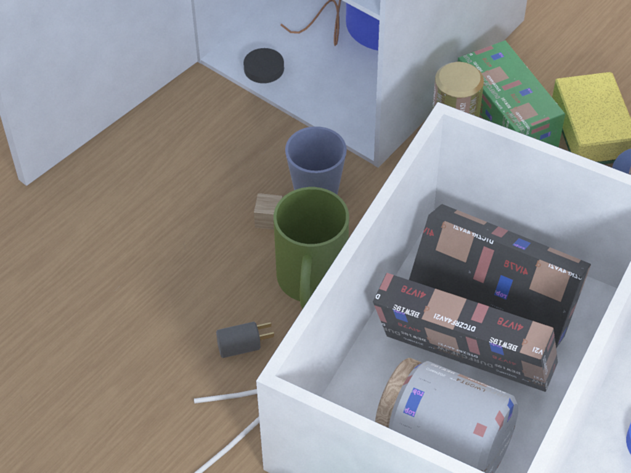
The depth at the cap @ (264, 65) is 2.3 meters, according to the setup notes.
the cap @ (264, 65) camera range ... 2.3 meters
